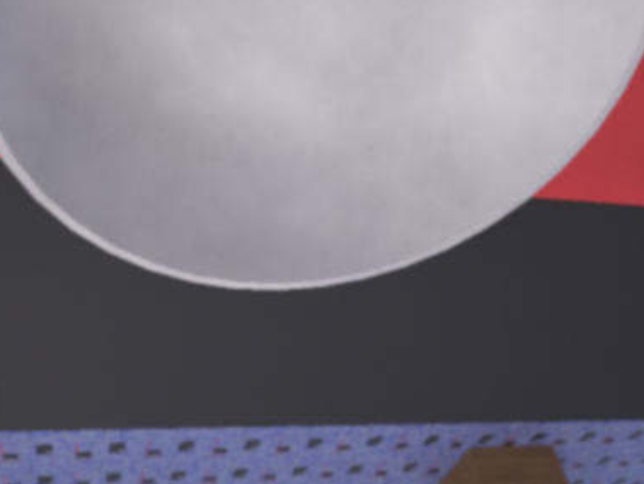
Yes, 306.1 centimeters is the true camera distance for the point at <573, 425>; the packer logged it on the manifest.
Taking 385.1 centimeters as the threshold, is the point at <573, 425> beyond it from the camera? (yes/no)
no

